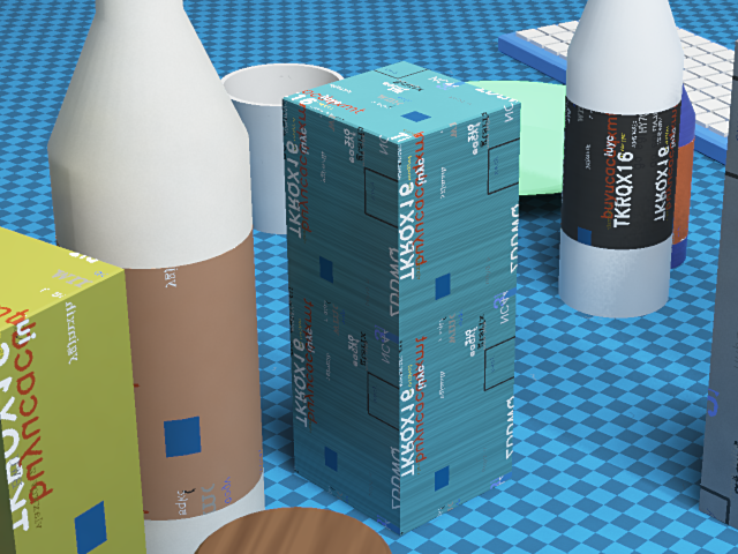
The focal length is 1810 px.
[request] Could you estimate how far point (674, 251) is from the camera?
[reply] Roughly 1.013 metres from the viewpoint.
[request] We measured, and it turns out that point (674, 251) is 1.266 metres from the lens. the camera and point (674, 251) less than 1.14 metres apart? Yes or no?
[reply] No.
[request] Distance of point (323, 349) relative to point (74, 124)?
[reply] 0.209 metres
